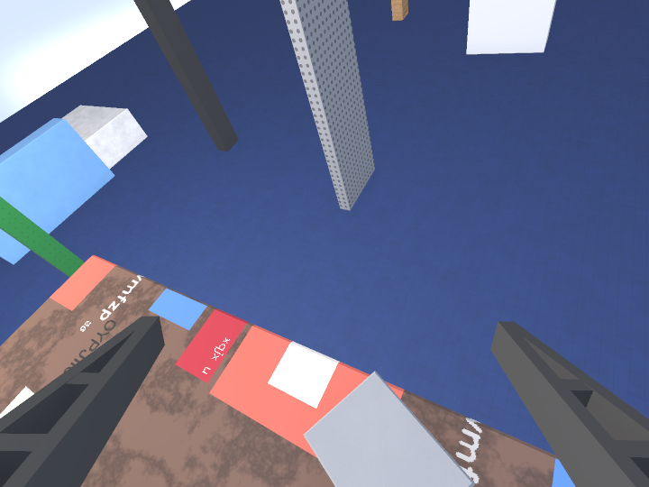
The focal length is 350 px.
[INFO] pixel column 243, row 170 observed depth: 73.9 inches
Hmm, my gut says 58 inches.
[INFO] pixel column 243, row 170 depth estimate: 73.9 inches
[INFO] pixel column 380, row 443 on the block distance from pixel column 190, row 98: 79.2 inches
